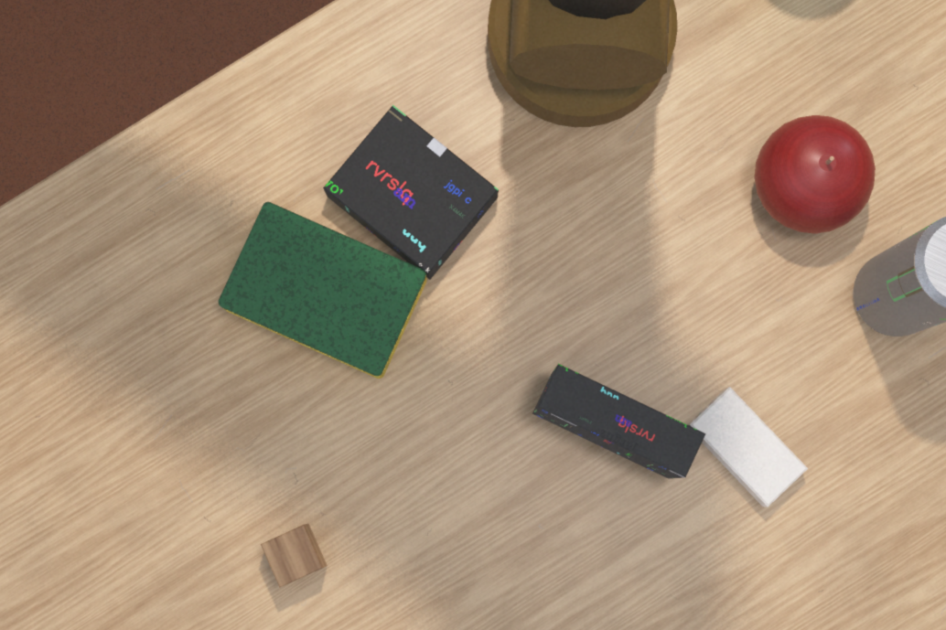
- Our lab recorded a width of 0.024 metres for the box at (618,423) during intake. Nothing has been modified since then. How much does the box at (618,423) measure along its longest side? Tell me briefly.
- 0.07 metres.
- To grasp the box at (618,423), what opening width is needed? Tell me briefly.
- 0.024 metres wide.
